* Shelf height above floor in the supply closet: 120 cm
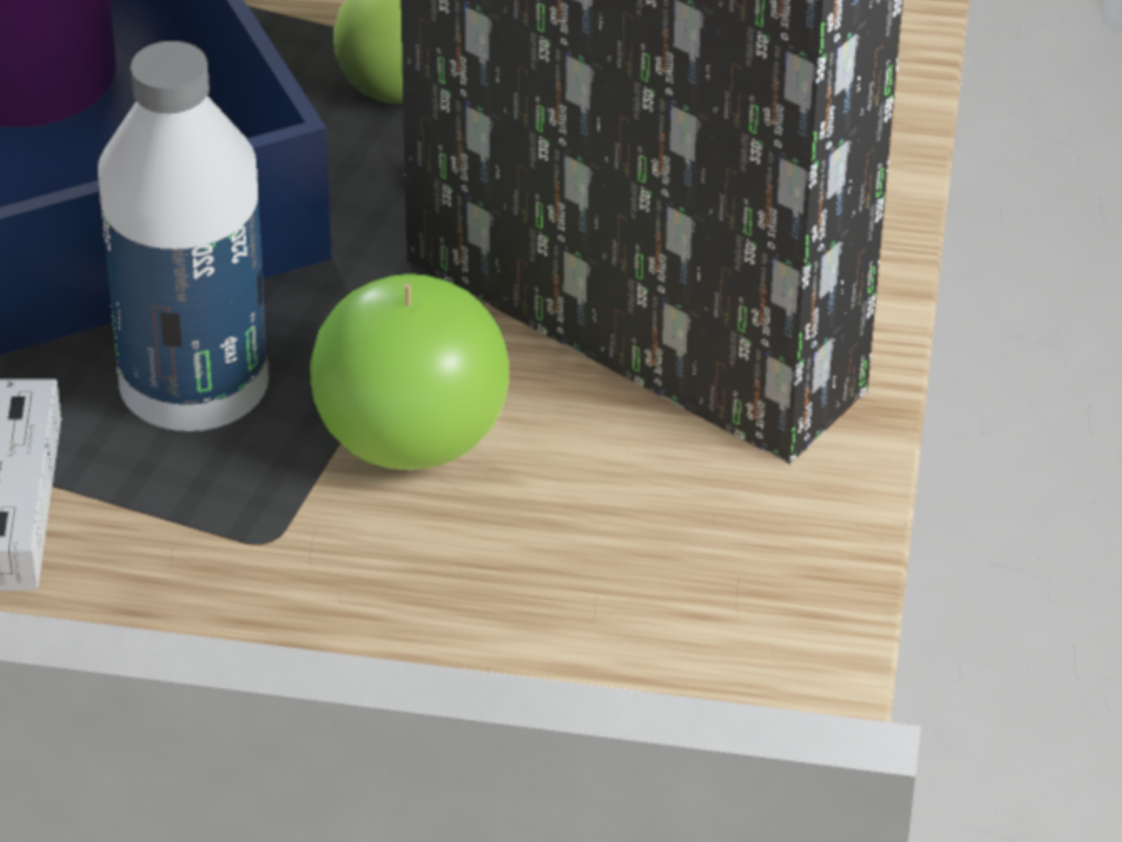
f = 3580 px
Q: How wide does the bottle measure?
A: 6 cm.
